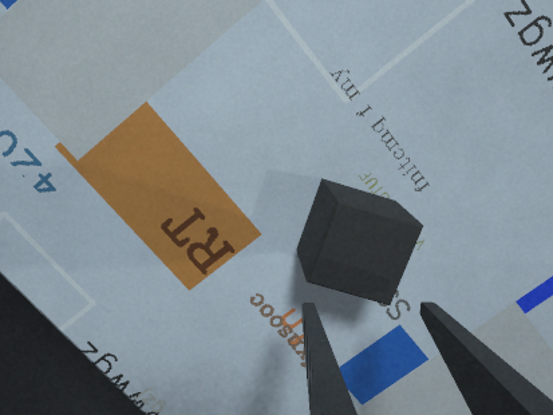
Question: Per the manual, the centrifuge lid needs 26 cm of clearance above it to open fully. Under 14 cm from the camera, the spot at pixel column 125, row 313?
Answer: No.

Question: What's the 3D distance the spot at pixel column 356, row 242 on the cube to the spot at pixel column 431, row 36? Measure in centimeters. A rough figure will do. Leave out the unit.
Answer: 7

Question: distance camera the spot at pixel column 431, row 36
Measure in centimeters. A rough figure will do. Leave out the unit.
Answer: 16

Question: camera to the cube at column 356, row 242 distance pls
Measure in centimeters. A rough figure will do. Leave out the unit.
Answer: 15

